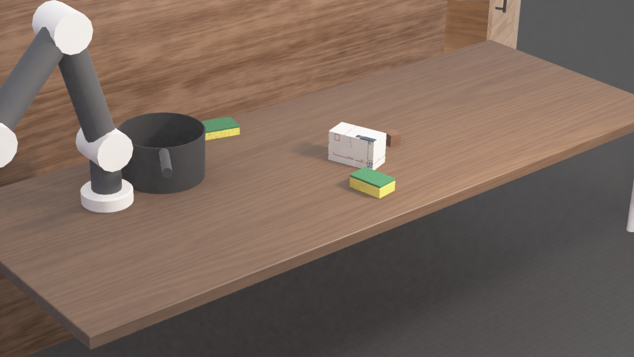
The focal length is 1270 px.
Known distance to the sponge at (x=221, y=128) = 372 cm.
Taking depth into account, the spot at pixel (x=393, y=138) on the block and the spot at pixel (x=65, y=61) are 104 cm apart.
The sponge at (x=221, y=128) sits 372 cm from the camera.
